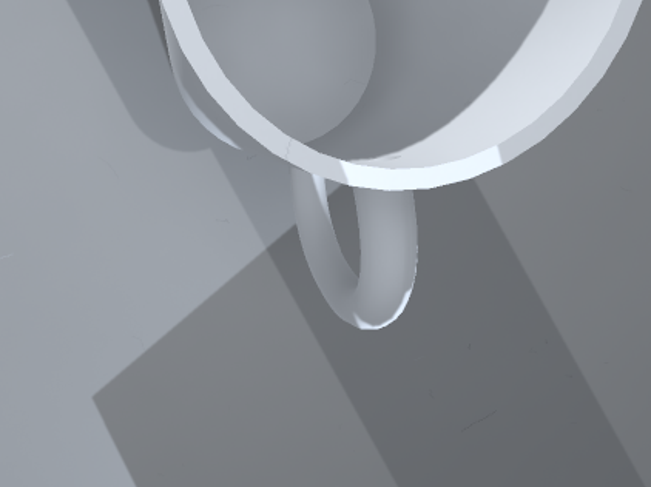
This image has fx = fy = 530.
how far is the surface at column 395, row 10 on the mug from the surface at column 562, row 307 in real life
12.9 centimeters
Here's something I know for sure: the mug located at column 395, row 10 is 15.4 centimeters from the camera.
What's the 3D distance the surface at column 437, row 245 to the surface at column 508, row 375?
6.2 centimeters
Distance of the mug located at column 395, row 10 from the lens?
15.4 centimeters
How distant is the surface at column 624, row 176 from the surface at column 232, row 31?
15 centimeters
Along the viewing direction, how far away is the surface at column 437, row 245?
19.7 centimeters
